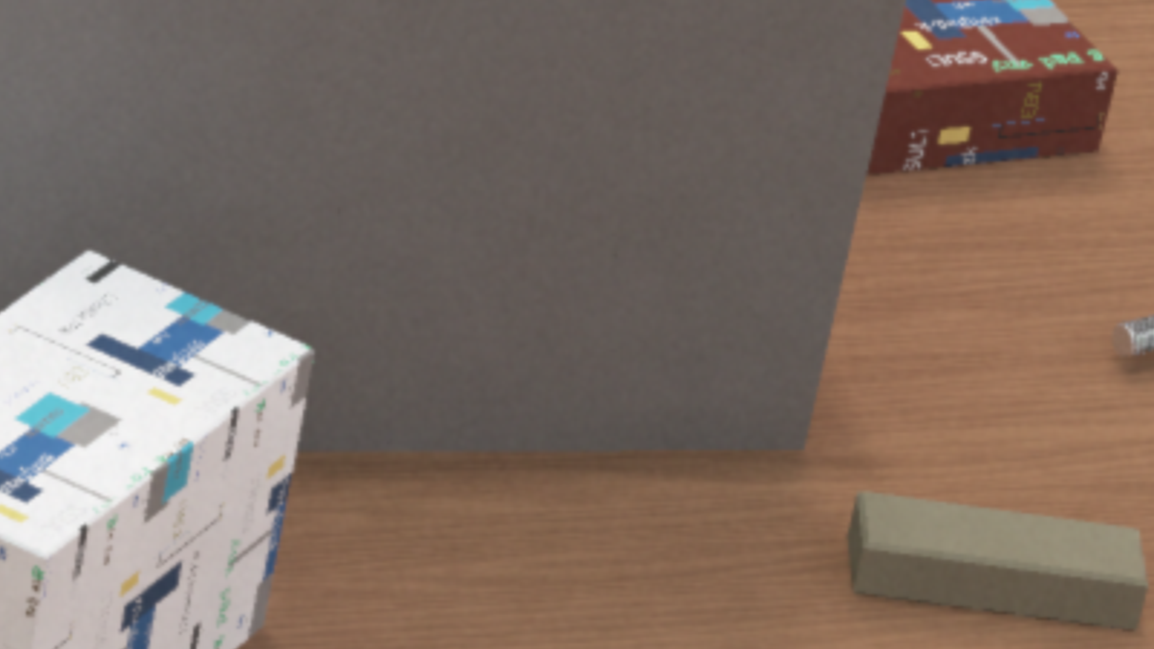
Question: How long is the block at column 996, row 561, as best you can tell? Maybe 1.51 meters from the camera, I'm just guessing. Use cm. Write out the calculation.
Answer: Distance from the camera: about 183.4 cm
Edge pixels: (850, 541), (1147, 581)
Apparent size = sqrt((1147 - 850)^2 + (581 - 541)^2) = 300 px
Focal length: about 7140 px
Physical size = distance from the camera * apparent size / focal length = 183.4 * 300 / 7140 = 7.7 cm
